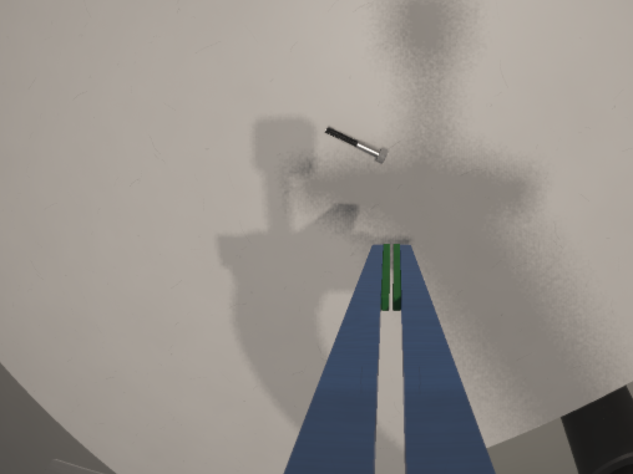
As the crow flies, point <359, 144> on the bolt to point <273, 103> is 0.057 m.
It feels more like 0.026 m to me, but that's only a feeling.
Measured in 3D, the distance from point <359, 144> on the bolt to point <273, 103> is 0.057 m.
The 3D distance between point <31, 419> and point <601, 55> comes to 2.503 m.
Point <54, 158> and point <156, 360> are 0.189 m apart.
